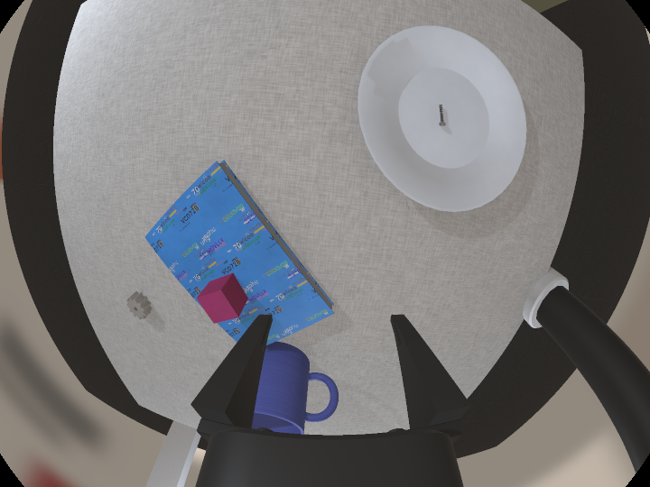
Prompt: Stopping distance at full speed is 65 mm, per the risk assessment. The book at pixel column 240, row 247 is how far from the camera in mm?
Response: 211 millimetres

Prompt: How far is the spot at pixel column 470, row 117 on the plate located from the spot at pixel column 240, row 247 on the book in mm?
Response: 245 millimetres

